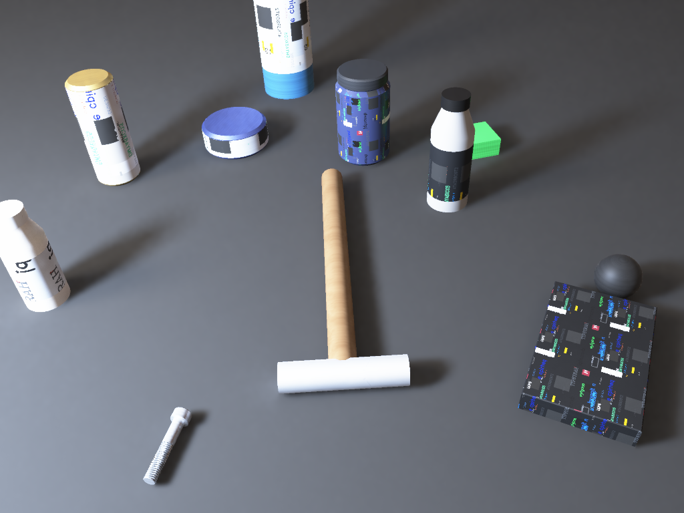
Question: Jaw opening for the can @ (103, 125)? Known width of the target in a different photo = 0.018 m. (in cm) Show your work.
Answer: Depth ≈ 73.4 cm
Opposite edges: (82, 134), (124, 120)
Span in pixels = √((124 − 82)² + (134 − 120)²) = 44 px
Focal length ≈ 630 px
Real span = depth × span in pixels ÷ focal length = 73.4 × 44 ÷ 630 = 5.1 cm
